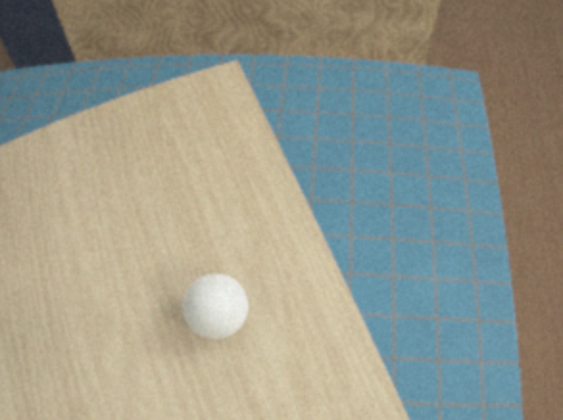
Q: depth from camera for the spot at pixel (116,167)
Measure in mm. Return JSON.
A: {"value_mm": 408}
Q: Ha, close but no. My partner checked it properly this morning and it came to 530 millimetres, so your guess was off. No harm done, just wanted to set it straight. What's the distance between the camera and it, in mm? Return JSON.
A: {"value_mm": 530}
